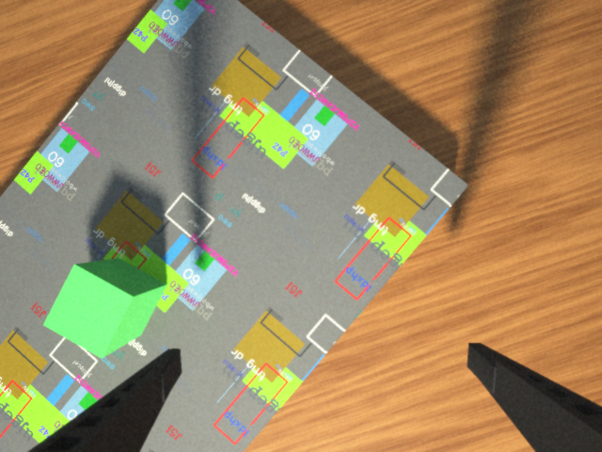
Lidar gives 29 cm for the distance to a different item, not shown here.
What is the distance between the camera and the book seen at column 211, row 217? Approx. 14.1 cm
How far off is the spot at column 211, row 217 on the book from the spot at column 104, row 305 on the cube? Approx. 5.3 cm
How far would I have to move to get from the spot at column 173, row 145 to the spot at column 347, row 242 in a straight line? Approx. 9.1 cm
